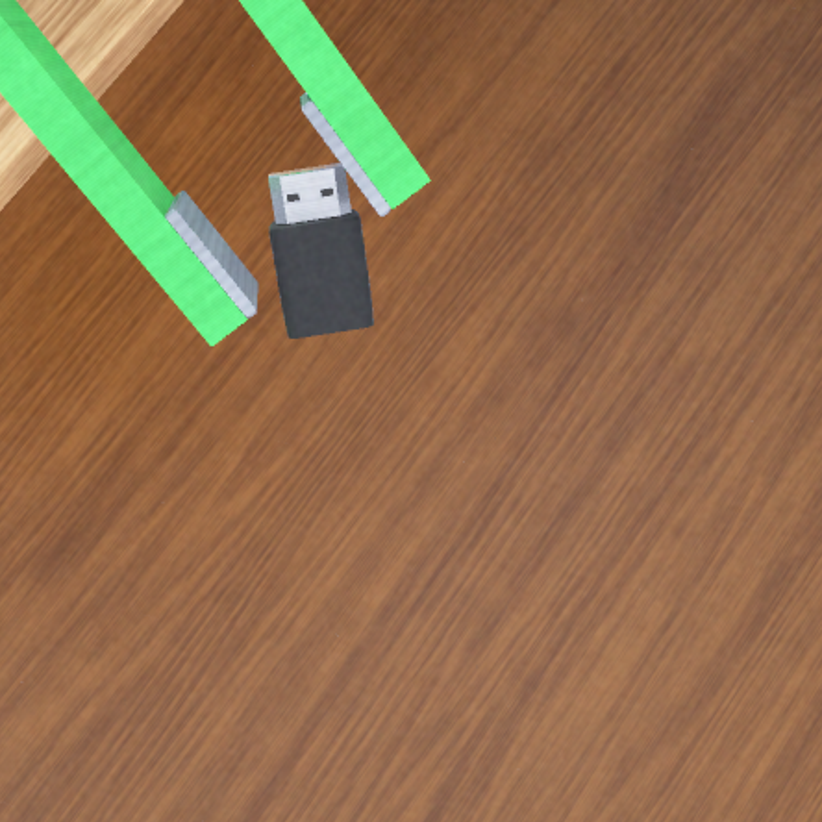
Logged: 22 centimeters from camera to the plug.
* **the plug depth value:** 22 centimeters
